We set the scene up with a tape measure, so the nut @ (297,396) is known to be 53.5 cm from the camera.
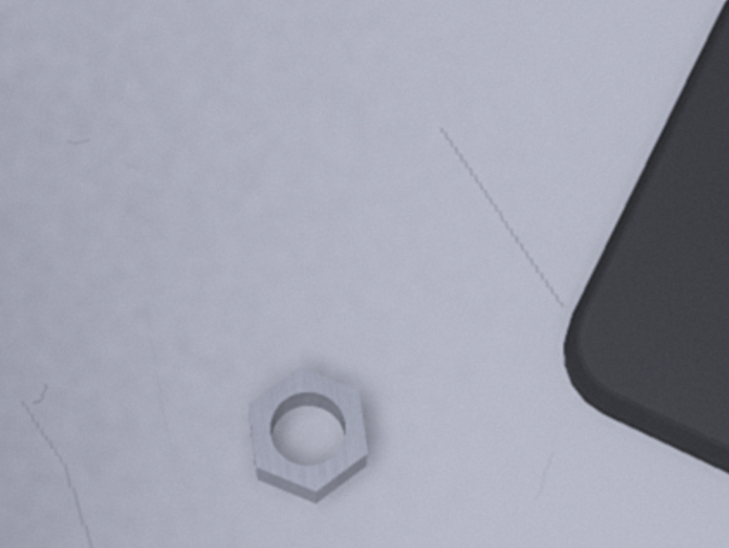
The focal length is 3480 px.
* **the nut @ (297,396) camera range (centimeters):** 53.5
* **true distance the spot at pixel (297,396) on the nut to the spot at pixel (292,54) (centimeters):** 5.9
